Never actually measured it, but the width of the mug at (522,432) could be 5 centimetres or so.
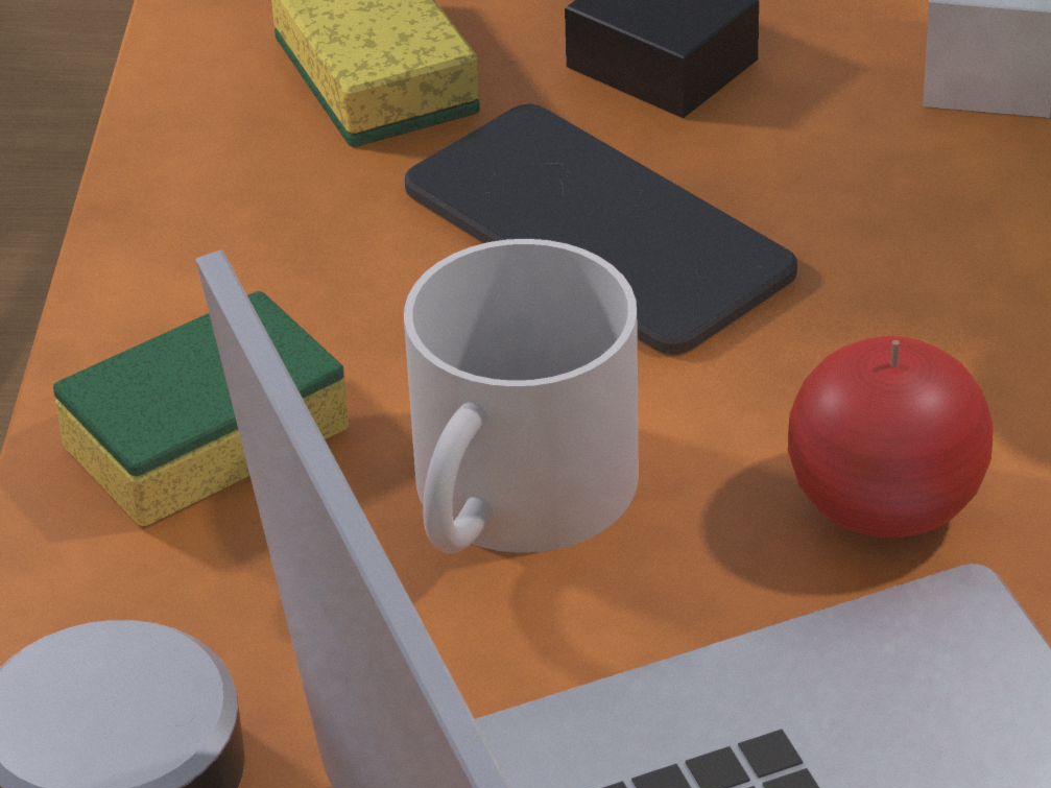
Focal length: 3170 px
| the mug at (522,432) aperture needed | 7.9 centimetres |
